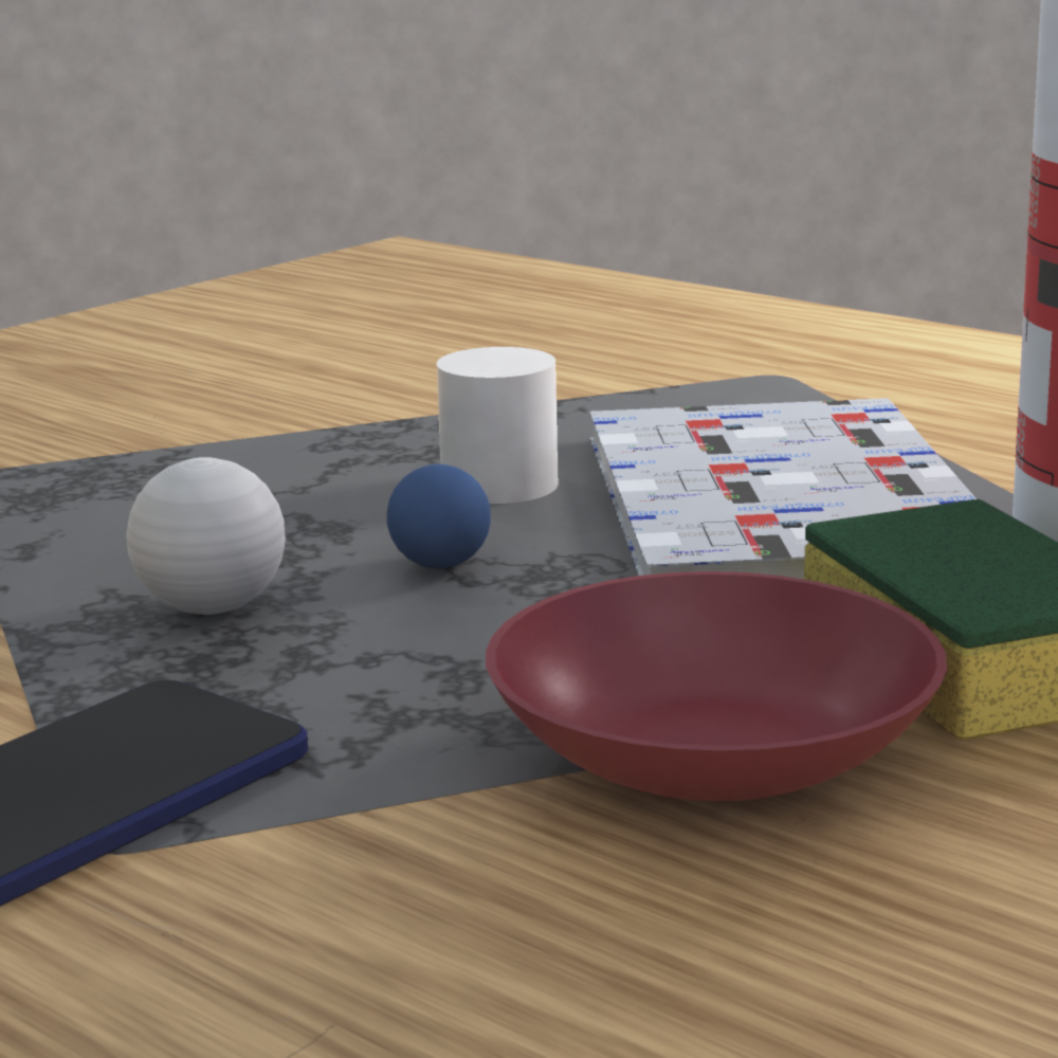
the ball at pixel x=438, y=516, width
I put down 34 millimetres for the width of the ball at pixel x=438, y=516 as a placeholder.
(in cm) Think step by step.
Depth ≈ 79.1 cm
Edge pixels: (386, 516), (490, 516)
Size in the image = 490 - 386 = 104 px
Focal length ≈ 2100 px
Physical size = depth × size in the image / focal length = 79.1 × 104 / 2100 = 3.9 cm
